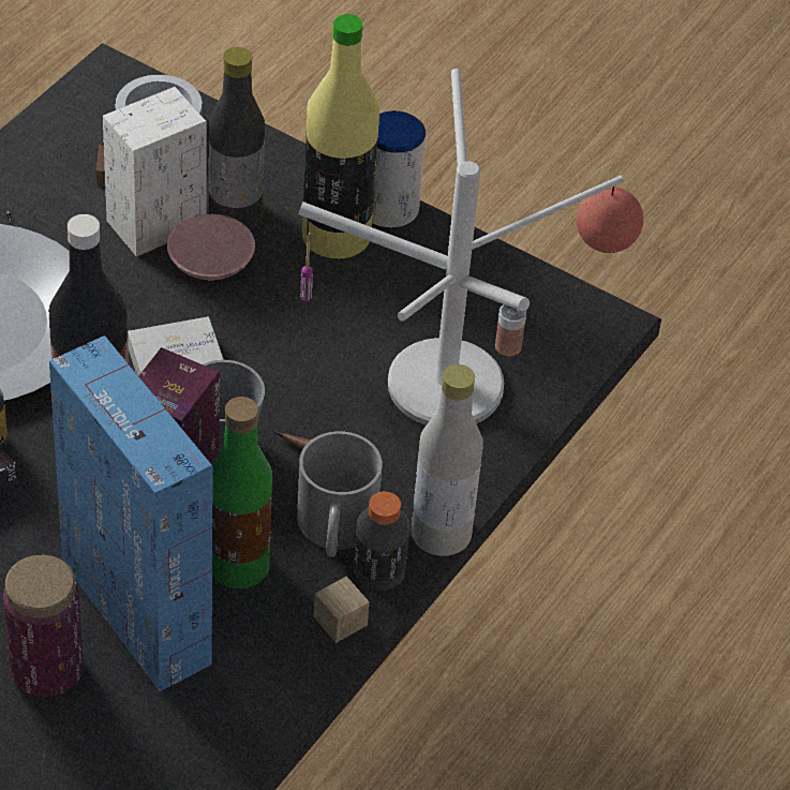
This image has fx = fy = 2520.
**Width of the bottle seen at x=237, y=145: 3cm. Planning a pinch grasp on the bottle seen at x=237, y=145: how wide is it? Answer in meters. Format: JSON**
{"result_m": 0.03}

